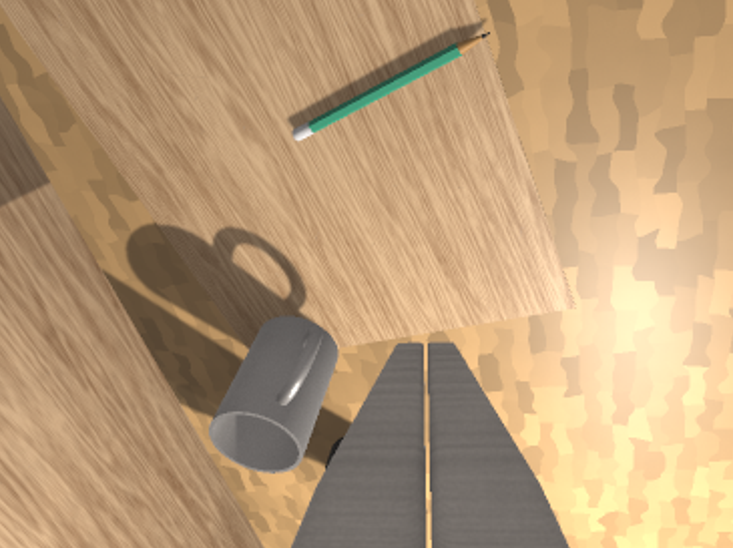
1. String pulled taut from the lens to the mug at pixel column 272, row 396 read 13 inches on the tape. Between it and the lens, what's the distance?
13 inches
